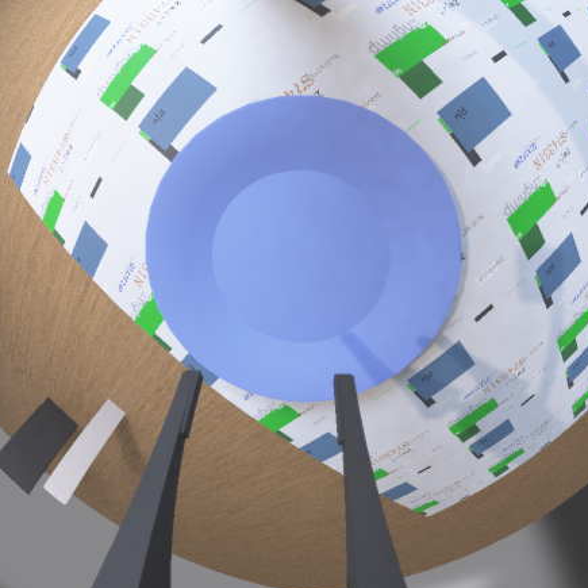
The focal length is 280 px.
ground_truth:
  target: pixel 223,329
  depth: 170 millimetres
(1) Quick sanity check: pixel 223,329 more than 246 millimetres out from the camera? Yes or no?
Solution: no
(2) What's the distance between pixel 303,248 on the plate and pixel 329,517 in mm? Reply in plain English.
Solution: Straight line: 1574 millimetres.
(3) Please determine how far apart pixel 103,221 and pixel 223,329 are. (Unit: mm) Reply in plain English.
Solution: 114 millimetres
